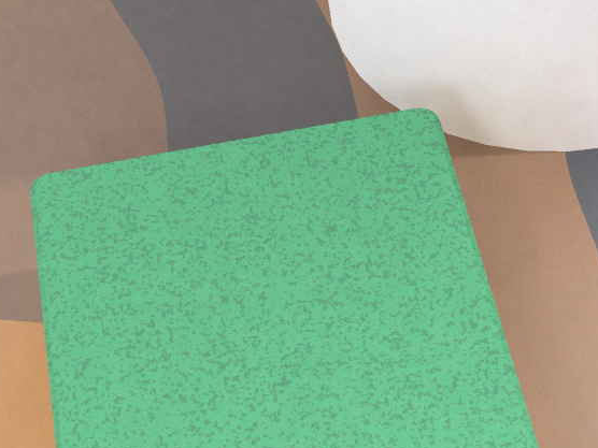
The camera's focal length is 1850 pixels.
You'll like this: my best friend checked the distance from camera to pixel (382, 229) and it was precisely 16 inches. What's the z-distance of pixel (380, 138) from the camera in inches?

~16.7 inches

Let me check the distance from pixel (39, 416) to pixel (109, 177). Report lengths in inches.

~2.3 inches

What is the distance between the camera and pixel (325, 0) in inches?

~20.1 inches

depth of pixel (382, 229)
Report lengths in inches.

16 inches

